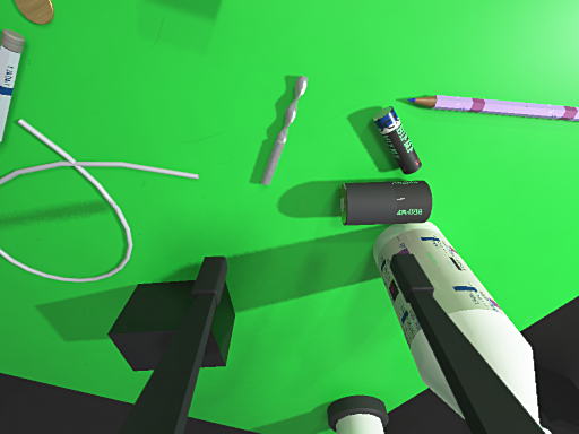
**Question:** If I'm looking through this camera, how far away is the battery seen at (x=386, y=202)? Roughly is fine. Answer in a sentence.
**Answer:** Relative to the camera, the battery seen at (x=386, y=202) sits at a depth of 20 cm.

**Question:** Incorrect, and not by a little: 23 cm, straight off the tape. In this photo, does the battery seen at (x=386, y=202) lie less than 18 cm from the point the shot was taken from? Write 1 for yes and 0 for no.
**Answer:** 0

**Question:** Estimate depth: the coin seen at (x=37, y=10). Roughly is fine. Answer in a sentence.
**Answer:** The distance from the camera to the coin seen at (x=37, y=10) is 19 cm.

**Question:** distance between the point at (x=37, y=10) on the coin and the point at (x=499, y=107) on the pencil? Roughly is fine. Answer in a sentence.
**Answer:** As the crow flies, the point at (x=37, y=10) on the coin to the point at (x=499, y=107) on the pencil is 33 cm.

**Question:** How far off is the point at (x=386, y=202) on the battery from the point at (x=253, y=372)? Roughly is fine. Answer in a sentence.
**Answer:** Going straight from the point at (x=386, y=202) on the battery to the point at (x=253, y=372) covers 35 cm.

